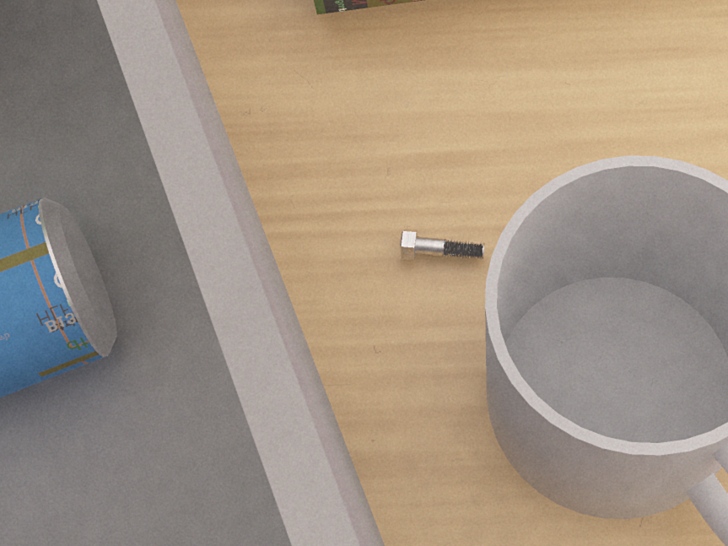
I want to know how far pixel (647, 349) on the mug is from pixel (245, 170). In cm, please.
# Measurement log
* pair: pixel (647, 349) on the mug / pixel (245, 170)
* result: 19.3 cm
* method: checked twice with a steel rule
19.3 cm
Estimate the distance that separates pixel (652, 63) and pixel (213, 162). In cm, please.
about 36.2 cm
